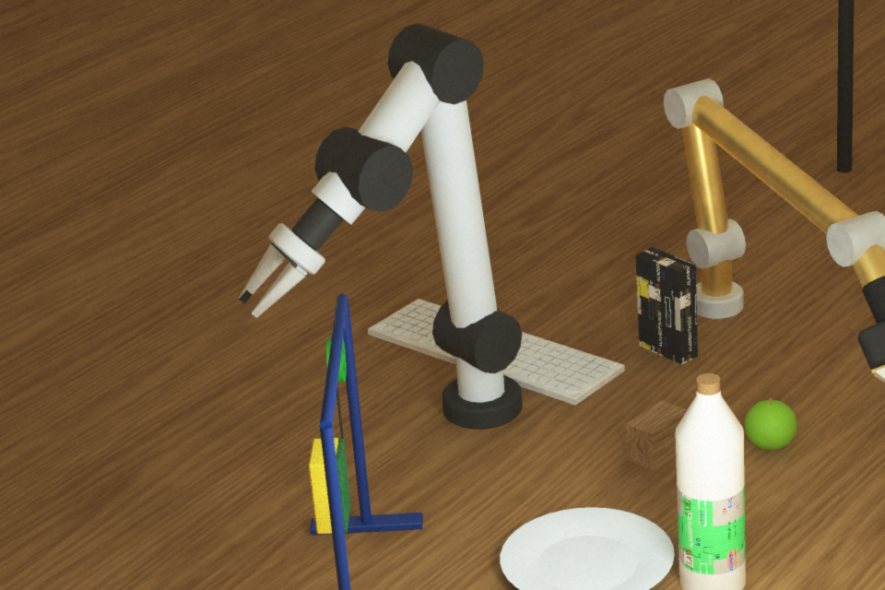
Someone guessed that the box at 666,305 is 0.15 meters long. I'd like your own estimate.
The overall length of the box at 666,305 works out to 0.17 meters.
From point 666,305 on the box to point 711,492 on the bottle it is 0.67 meters.
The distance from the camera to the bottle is 2.77 meters.
